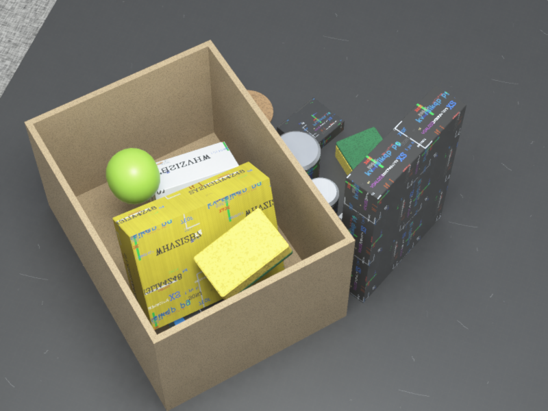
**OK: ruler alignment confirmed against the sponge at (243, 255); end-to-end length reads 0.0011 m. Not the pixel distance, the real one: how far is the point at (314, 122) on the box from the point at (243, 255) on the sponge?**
around 0.39 m

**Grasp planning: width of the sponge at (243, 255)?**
around 0.08 m

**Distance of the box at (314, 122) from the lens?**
around 1.91 m

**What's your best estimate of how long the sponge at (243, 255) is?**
I think there's been a mix-up: it looks like 0.11 m, not 0.0011 m.

